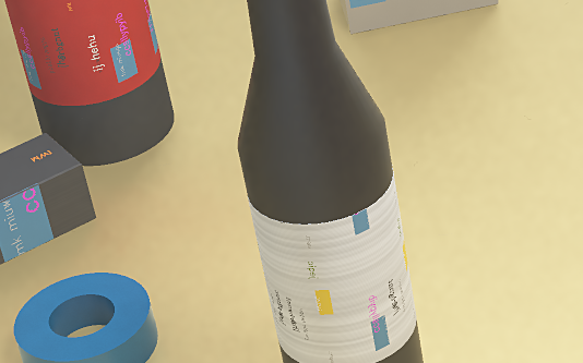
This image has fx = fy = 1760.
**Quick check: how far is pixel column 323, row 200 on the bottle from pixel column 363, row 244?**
2.9 centimeters

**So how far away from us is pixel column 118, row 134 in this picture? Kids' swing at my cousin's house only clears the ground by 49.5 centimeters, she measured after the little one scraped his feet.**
96.3 centimeters

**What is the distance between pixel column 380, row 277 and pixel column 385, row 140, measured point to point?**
5.8 centimeters

